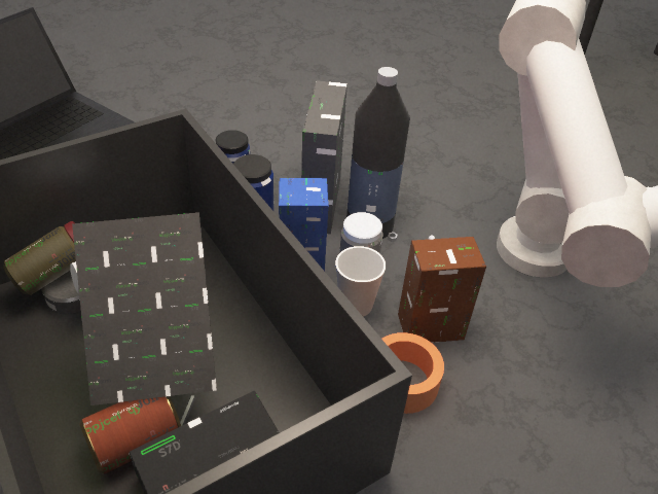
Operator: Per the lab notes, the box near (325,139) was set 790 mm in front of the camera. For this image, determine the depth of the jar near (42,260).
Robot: 735 mm
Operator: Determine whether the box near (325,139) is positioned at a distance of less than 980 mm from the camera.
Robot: yep
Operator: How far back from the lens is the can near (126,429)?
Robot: 611 mm
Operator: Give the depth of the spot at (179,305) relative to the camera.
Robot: 629 mm
